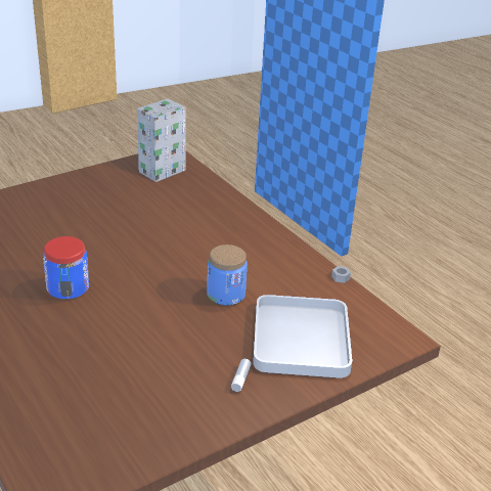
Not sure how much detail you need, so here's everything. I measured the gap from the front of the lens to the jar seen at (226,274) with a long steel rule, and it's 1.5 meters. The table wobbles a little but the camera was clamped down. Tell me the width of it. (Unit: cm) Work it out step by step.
Depth ≈ 150.0 cm (as stated)
Opposite edges: (207, 273), (246, 275)
Size in pixels = √((246 − 207)² + (275 − 273)²) = 39 px
Focal length ≈ 790 px
Actual size = depth × size in pixels ÷ focal length = 150.0 × 39 ÷ 790 = 7.4 cm
